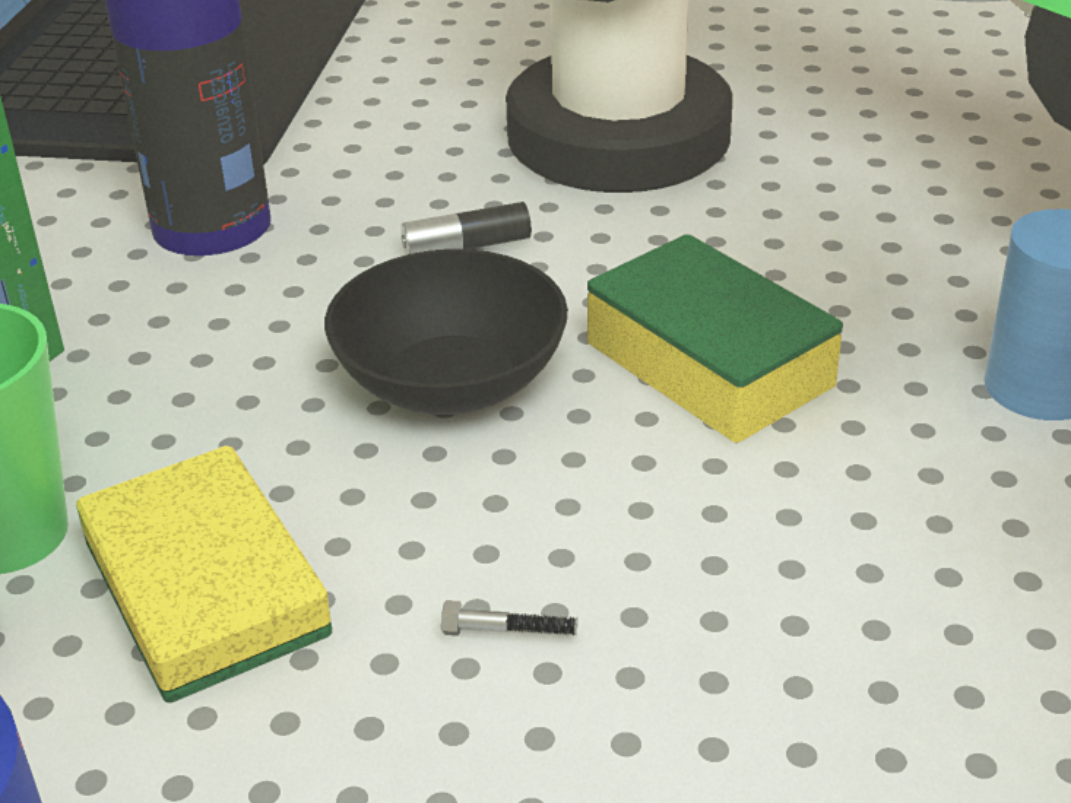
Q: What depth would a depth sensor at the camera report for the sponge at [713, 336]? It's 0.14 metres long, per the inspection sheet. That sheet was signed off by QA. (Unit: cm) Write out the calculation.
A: Actual size ~ 14.0 cm (given)
Edges: (601, 275), (814, 396)
Size in pixels = sqrt((814 - 601)**2 + (396 - 275)**2) = 245 px
Focal length ~ 1510 px
Distance = focal length * actual size / size in pixels = 1510 * 14.0 / 245 = 86.3 cm
